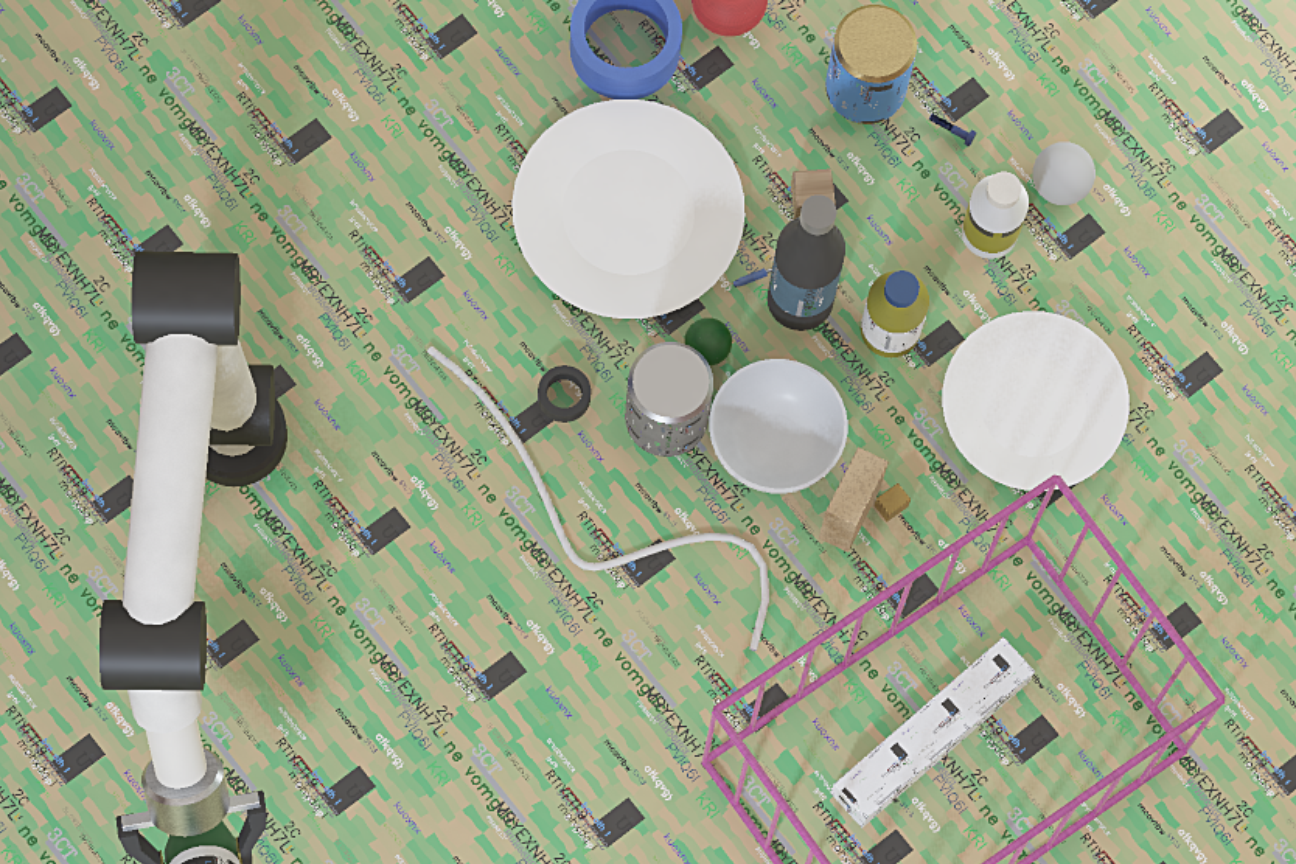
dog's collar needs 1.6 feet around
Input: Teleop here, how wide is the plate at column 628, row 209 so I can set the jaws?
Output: 0.7 feet or so.
